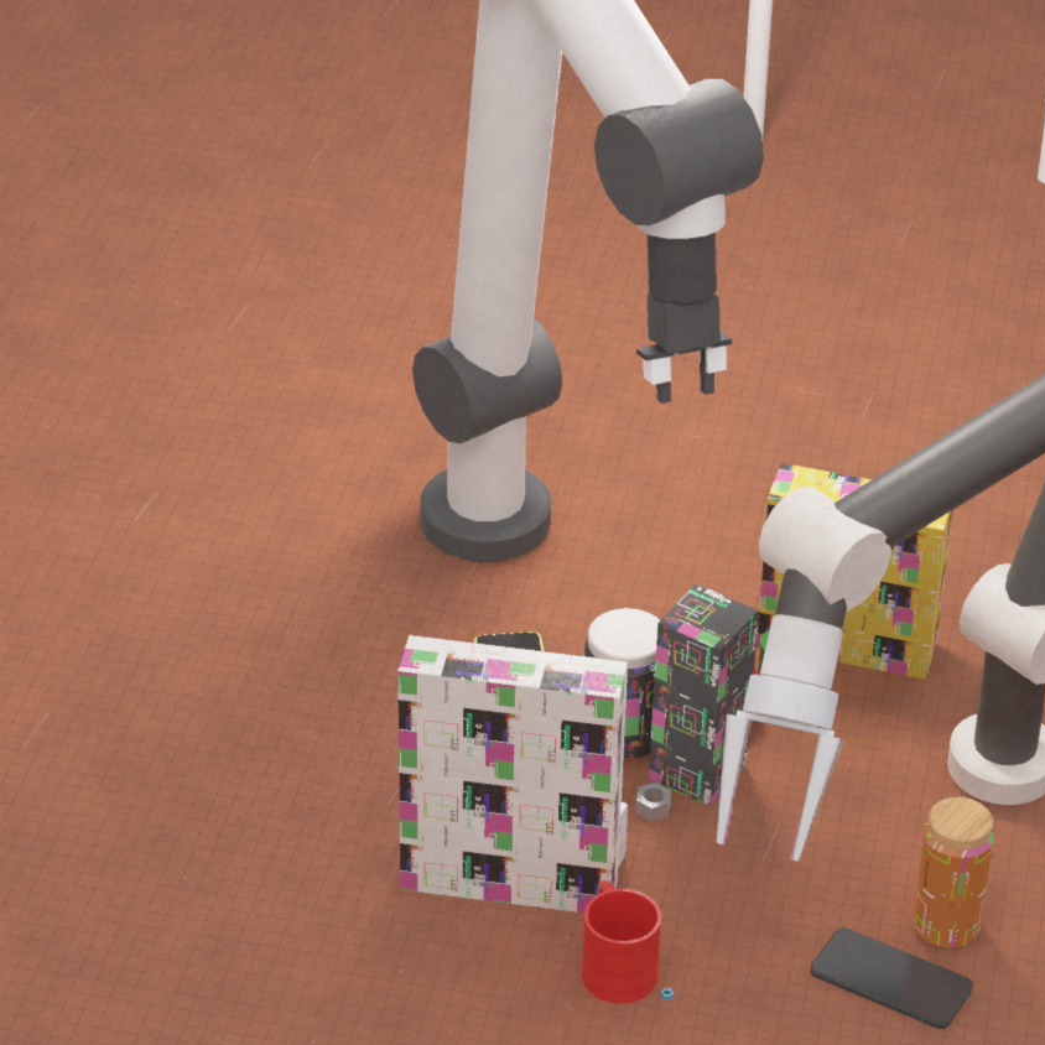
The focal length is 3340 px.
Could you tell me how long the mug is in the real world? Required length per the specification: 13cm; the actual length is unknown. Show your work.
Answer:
Distance ≈ 306.2 cm
Edges: (617, 1003), (624, 889)
Size in pixels = sqrt((624 - 617)^2 + (1003 - 889)^2) = 114 px
Actual size = distance * size in pixels / focal length = 306.2 * 114 / 3340 = 10.5 cm
